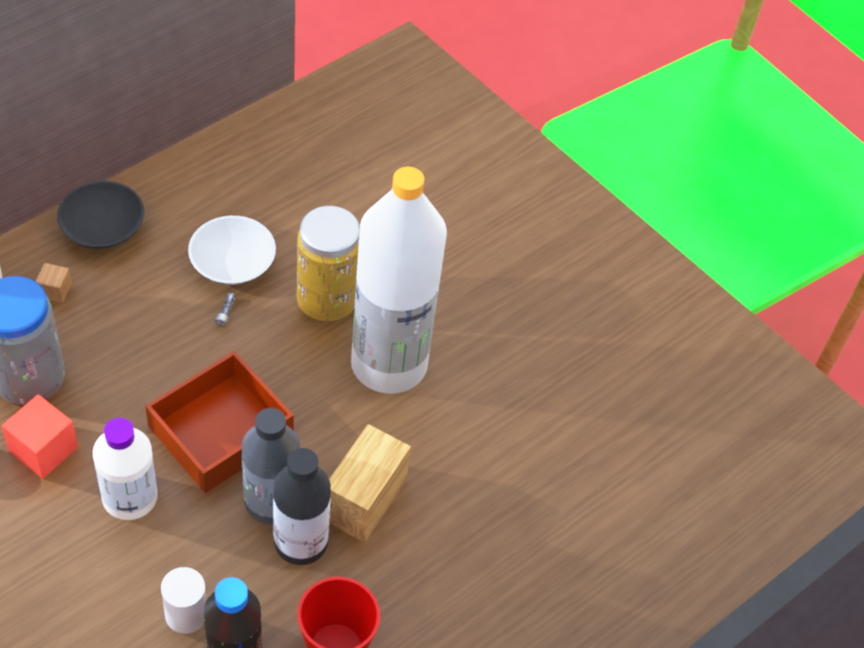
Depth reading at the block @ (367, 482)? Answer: roughly 1.47 m
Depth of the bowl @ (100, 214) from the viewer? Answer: roughly 1.77 m
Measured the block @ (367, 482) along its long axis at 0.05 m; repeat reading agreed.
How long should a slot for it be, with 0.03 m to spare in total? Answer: 0.08 m
